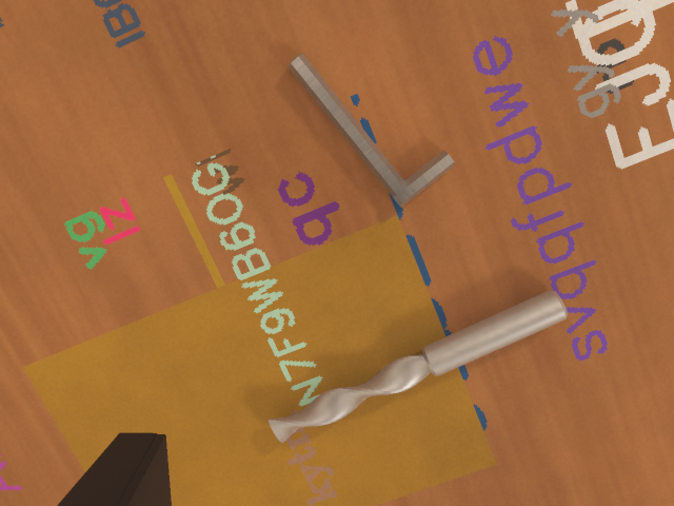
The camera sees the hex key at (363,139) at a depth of 13 centimeters.
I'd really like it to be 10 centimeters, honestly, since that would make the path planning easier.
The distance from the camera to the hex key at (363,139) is 13 centimeters.
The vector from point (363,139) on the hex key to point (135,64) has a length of 5 centimeters.
